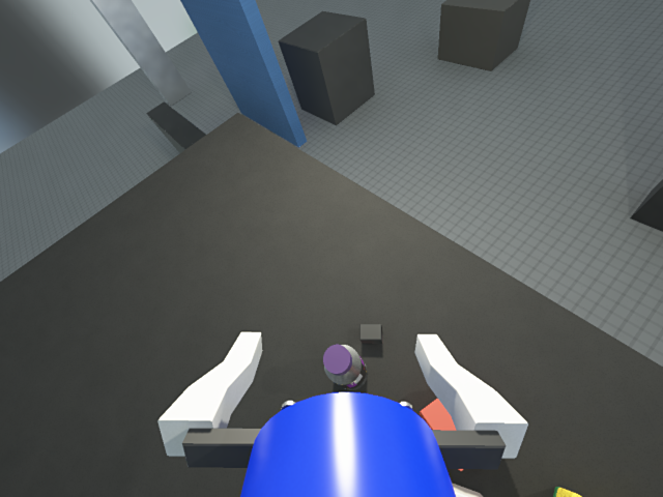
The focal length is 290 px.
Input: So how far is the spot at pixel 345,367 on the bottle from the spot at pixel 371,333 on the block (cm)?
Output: It comes to 9.1 centimetres.
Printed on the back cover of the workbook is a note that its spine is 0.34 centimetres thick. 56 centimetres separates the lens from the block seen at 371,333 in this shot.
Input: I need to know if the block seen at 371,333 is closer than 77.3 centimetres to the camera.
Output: yes
